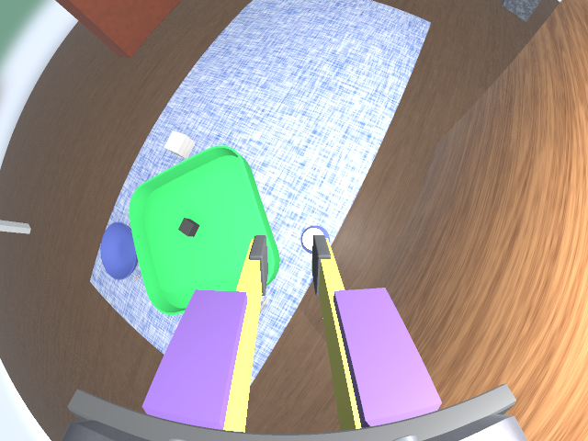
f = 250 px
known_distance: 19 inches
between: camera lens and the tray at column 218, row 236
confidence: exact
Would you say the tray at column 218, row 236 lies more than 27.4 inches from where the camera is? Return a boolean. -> false
